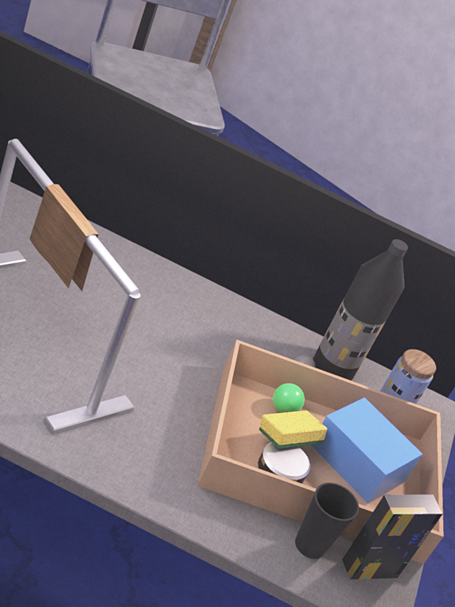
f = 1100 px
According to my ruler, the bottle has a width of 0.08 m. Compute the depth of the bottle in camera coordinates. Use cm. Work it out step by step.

Real size = 8.0 cm (your figure)
Opposite edges: (345, 297), (386, 319)
Size in the image = √((386 − 345)² + (319 − 297)²) = 47 px
Depth = focal length × real size / size in the image = 1100 × 8.0 / 47 = 187.2 cm
